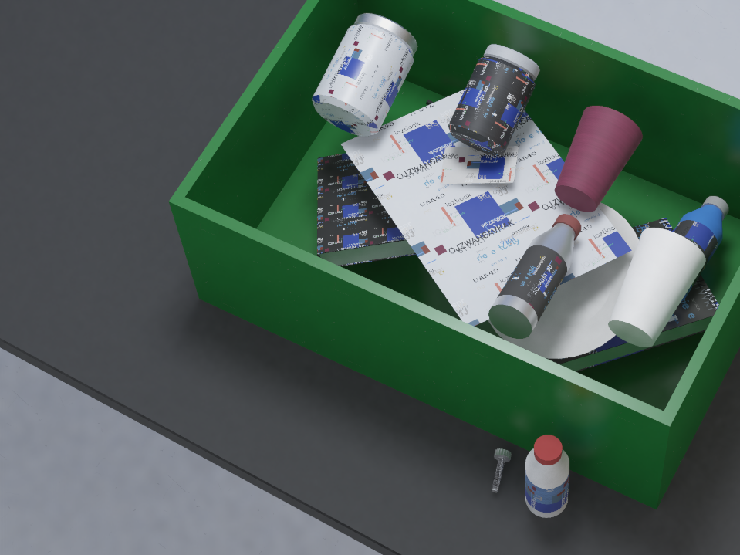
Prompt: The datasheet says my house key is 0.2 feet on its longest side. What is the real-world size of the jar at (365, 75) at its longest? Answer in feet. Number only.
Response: 0.4

